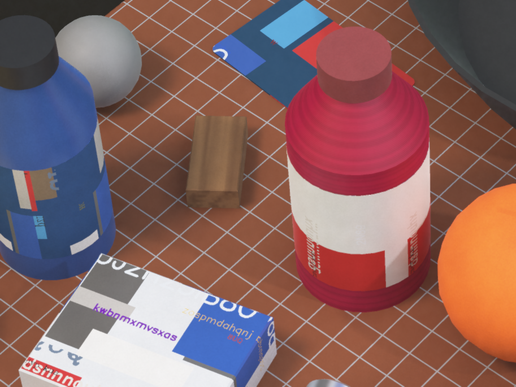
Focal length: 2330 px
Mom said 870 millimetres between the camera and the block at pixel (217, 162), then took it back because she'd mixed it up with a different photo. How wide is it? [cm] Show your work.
Distance: about 104.8 cm
Edges: (190, 158), (244, 164)
Size in the image = sqrt((244 - 190)^2 + (164 - 158)^2) = 54 px
Real size = distance * size in the image / focal length = 104.8 * 54 / 2330 = 2.4 cm
